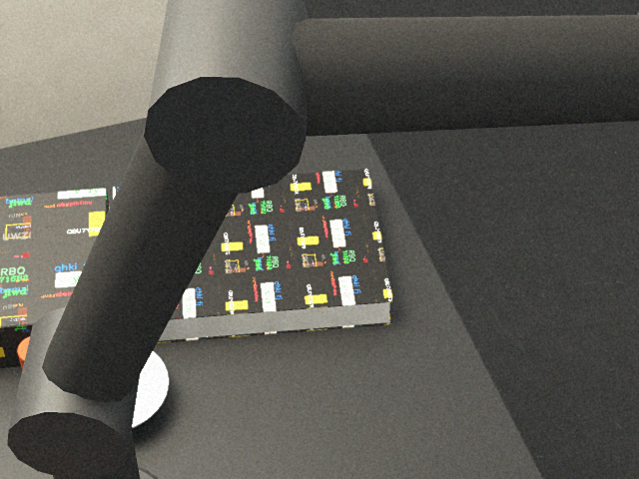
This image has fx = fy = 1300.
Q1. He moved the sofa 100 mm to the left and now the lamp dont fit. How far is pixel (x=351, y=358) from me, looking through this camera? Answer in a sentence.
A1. Pixel (x=351, y=358) is at a depth of 1030 mm.

